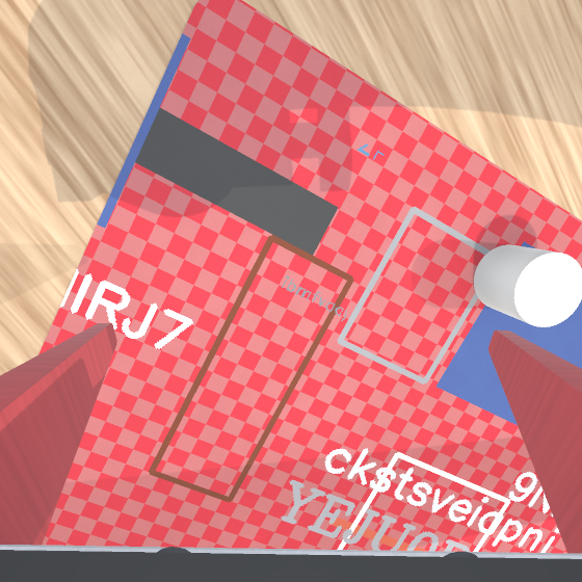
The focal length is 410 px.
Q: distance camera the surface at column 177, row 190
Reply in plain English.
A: About 7.7 inches.
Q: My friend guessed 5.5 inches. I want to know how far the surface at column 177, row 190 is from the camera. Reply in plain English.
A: 7.7 inches.
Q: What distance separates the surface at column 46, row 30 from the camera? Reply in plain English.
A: Maybe 6.9 inches.
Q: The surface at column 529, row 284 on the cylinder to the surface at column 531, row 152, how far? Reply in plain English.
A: Straight line: 3 inches.
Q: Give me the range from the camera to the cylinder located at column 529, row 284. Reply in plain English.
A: It's about 7.5 inches away.
